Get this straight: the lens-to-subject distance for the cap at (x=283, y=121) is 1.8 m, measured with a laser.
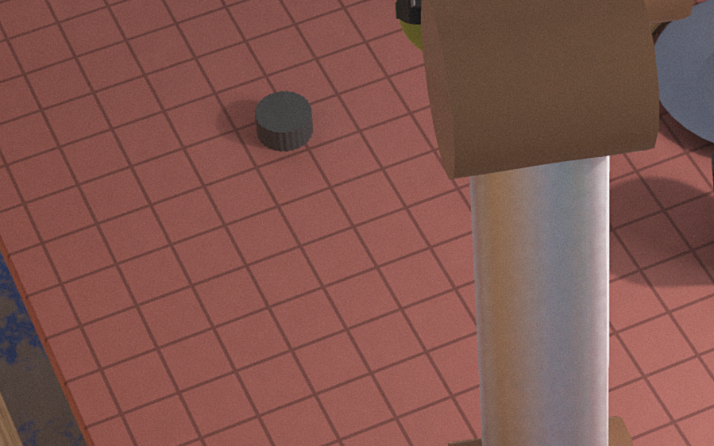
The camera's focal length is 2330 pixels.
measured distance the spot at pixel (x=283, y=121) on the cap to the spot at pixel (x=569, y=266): 0.6 m
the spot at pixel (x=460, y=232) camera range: 1.7 m
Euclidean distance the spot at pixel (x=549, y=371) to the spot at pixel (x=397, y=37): 0.7 m
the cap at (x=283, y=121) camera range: 1.8 m
